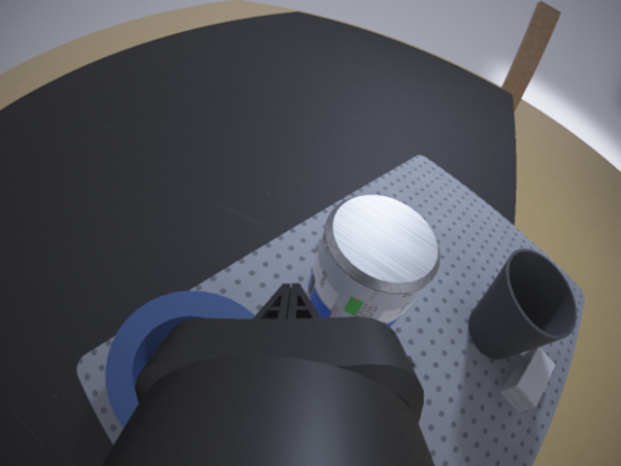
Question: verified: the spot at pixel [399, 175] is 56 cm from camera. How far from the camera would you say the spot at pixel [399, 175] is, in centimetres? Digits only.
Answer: 56

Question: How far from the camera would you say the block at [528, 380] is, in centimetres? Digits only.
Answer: 28.8

